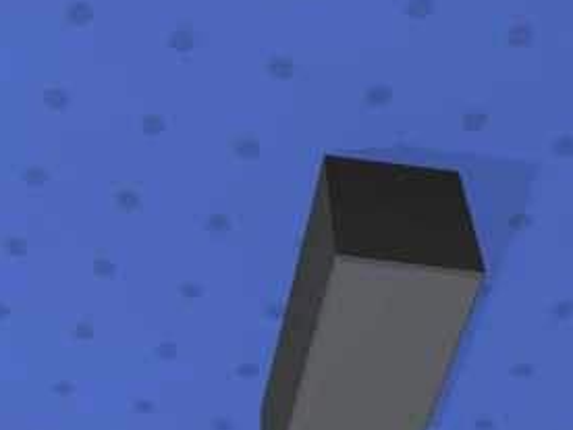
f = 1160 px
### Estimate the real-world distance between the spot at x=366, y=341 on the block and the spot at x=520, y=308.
1.9 inches

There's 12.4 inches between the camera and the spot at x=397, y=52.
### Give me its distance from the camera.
12.4 inches

